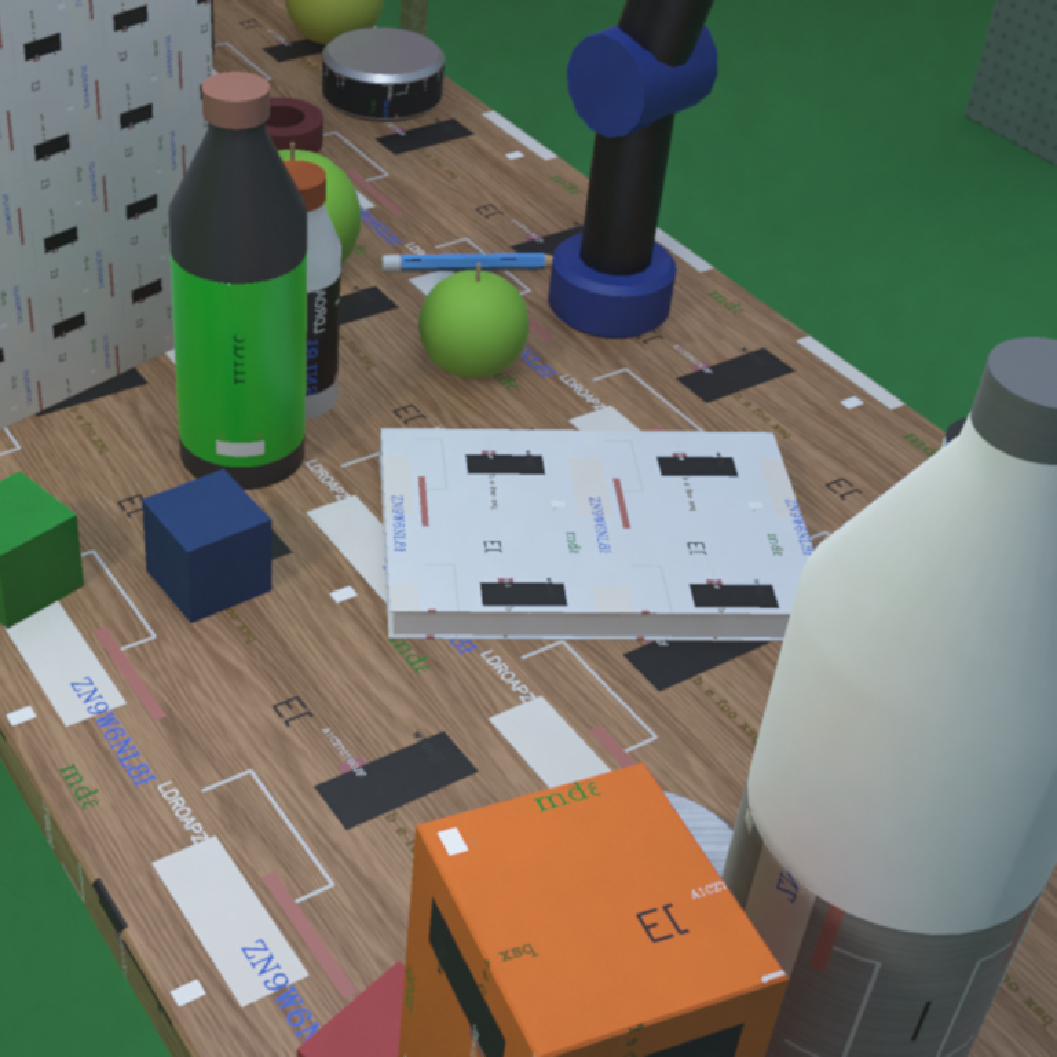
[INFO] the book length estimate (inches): 8
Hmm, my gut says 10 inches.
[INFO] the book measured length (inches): 8
